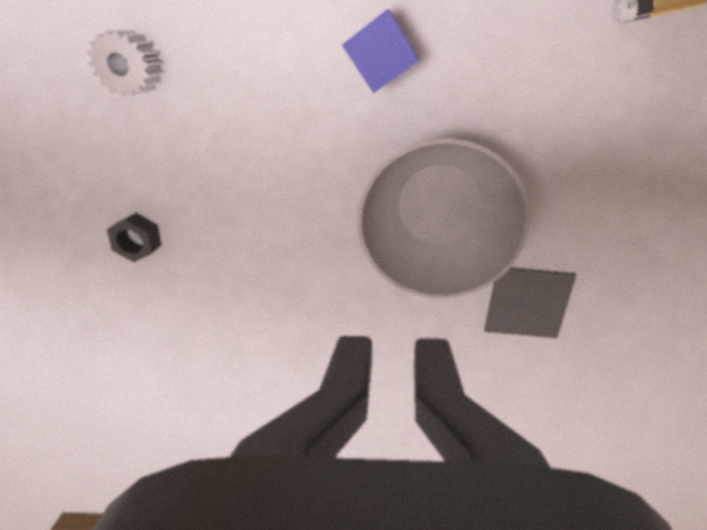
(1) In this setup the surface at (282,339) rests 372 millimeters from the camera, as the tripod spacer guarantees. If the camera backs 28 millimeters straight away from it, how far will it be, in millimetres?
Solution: 400
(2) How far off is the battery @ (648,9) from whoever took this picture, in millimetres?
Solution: 224
